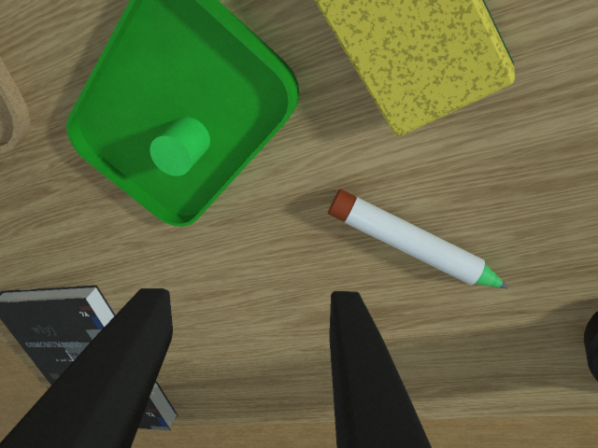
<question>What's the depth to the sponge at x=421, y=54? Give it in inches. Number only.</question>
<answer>10.6</answer>
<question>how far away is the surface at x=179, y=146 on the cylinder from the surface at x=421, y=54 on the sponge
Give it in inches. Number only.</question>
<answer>6.1</answer>
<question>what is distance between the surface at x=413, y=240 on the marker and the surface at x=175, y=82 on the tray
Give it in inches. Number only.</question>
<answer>7.2</answer>
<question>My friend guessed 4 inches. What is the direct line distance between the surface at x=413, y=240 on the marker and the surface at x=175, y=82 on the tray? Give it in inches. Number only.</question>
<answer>7.2</answer>
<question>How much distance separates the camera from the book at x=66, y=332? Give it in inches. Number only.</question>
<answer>20.4</answer>
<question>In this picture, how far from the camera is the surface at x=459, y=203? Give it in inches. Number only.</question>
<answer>13.3</answer>
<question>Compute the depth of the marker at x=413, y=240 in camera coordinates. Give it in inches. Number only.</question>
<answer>13.5</answer>
